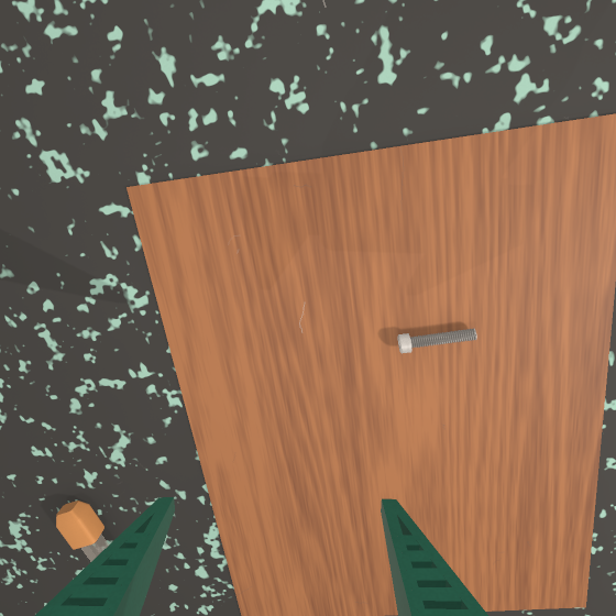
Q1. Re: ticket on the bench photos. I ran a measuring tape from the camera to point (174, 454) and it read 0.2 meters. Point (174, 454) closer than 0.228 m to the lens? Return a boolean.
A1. true

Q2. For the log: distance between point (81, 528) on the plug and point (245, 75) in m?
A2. 0.209 m

